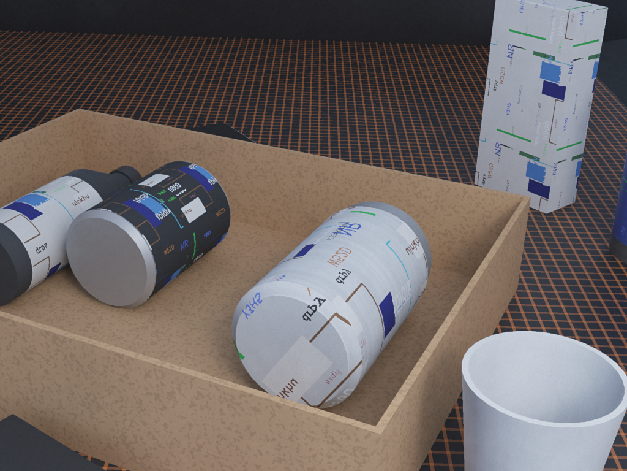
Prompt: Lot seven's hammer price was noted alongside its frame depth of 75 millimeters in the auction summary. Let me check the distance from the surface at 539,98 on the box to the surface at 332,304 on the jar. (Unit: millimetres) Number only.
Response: 370

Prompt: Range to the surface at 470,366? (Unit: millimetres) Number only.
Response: 432

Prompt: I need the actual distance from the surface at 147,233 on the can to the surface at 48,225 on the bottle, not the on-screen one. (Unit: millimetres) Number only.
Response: 84

